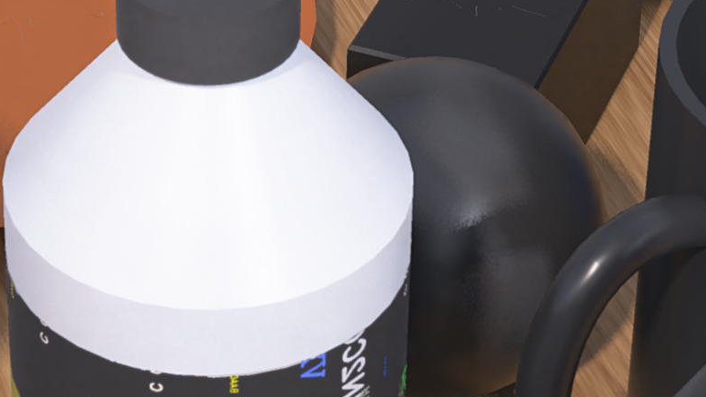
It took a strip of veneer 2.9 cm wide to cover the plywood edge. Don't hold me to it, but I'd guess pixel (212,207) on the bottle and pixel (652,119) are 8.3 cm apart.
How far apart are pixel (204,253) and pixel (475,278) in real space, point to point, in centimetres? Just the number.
10.2
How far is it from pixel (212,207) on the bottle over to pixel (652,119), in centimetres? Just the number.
9.7
